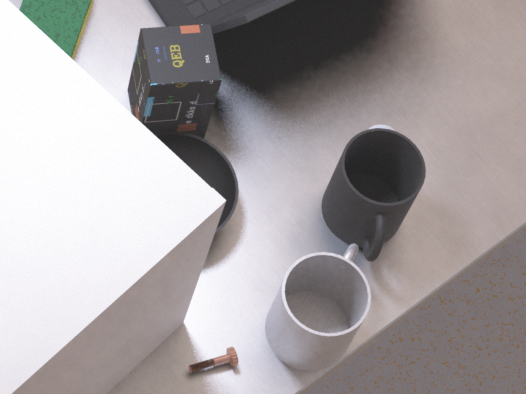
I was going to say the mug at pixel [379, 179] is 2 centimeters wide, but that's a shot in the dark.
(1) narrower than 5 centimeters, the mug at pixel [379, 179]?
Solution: No.
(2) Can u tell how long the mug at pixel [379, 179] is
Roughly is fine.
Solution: 13 centimeters.
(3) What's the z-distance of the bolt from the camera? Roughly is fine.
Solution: 190 centimeters.
